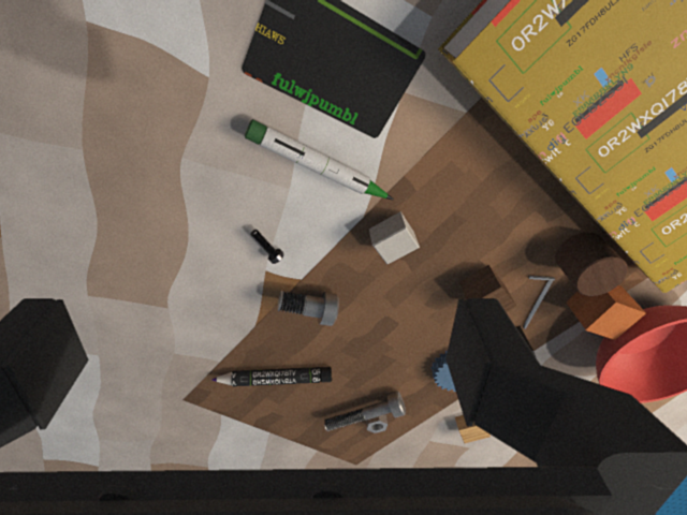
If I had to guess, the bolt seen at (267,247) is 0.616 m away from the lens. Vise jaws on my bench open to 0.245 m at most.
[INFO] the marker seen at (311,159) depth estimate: 0.249 m
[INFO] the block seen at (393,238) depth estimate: 0.277 m
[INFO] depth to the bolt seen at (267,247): 0.29 m
